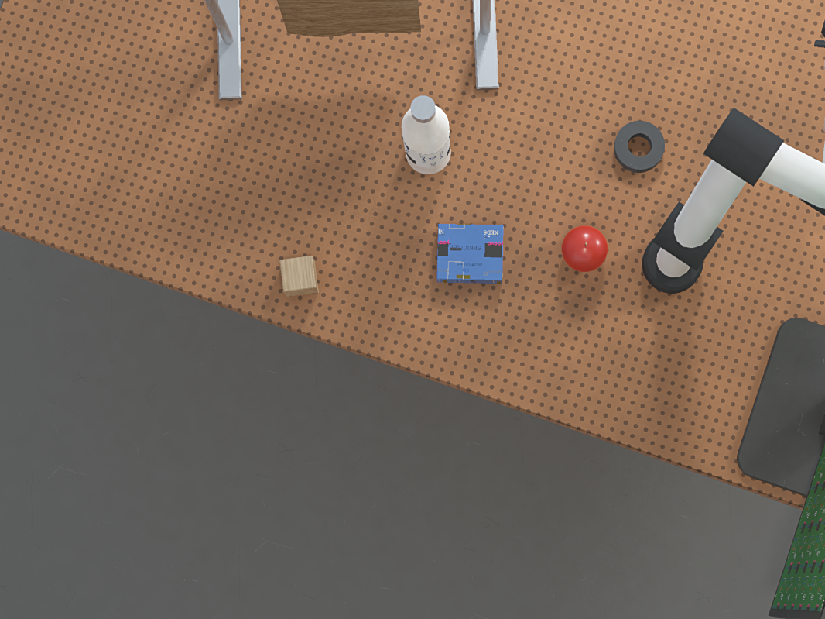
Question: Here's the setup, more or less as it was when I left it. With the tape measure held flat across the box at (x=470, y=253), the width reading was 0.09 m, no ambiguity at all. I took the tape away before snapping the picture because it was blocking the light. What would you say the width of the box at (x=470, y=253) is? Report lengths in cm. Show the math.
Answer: True size ~ 9.0 cm (your figure)
There's nothing to calculate: the width is 9.0 cm.
